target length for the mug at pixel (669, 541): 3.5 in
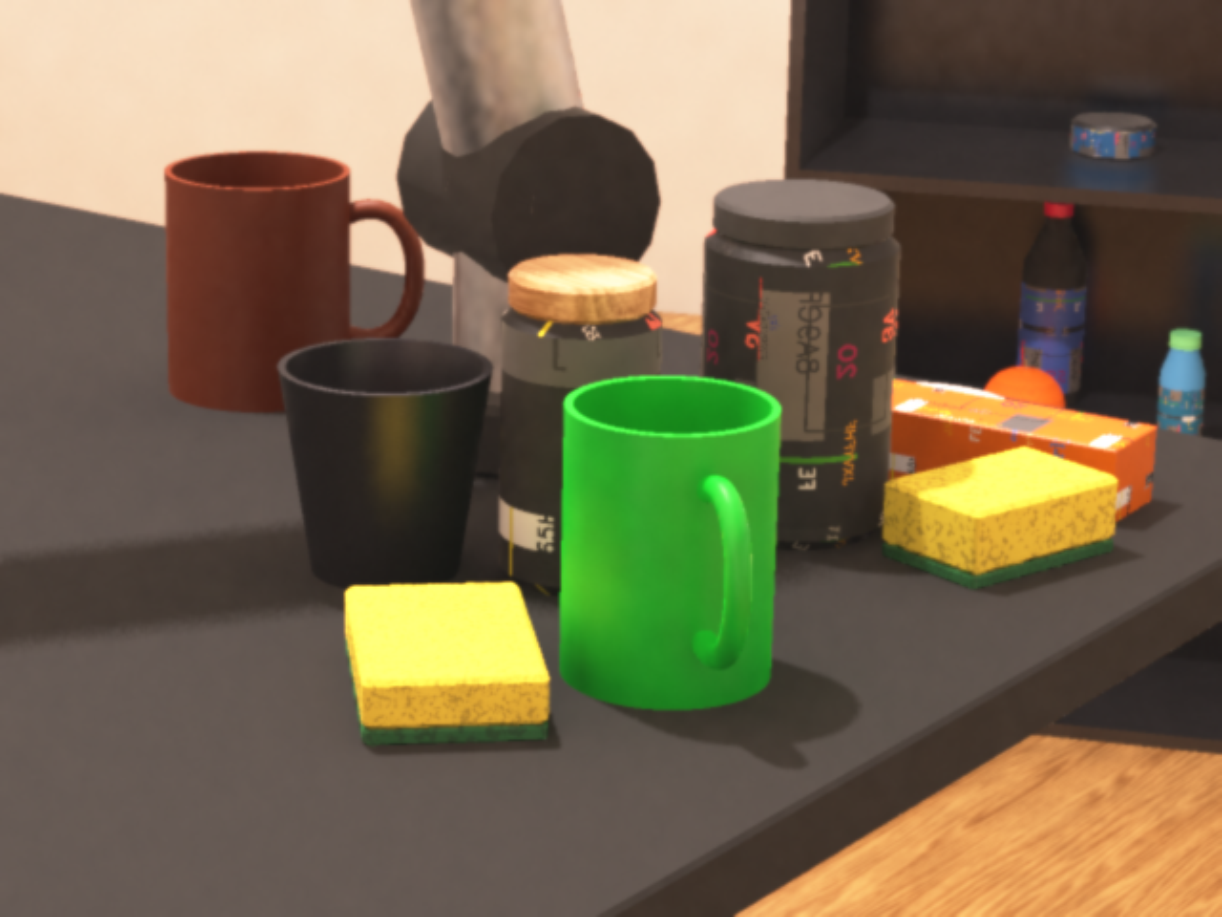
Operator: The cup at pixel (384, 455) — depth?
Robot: 51.1 in.
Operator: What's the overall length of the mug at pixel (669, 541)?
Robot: 5.2 in.
